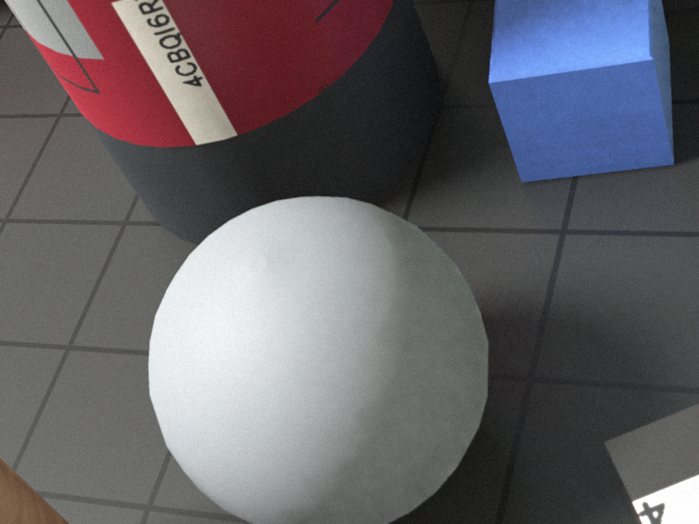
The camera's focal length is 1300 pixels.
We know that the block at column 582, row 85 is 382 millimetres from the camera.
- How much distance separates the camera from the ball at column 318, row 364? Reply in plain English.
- The distance between the lens and the ball at column 318, row 364 is 300 millimetres.
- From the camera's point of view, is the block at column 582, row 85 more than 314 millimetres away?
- yes
